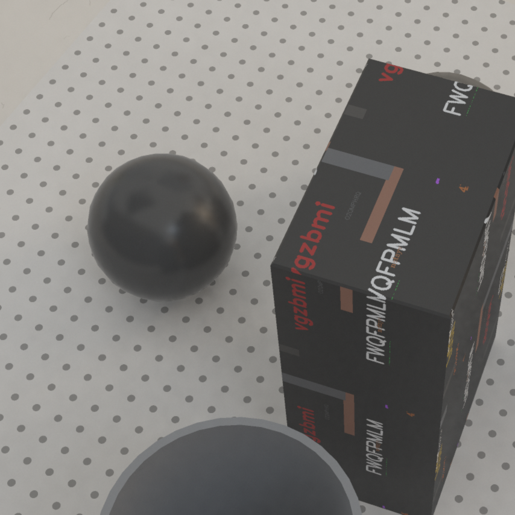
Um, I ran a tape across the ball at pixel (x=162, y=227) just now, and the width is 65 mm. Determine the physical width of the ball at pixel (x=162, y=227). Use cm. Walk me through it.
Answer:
True size ≈ 6.5 cm (as stated)
There's nothing to calculate: the width is 6.5 cm.
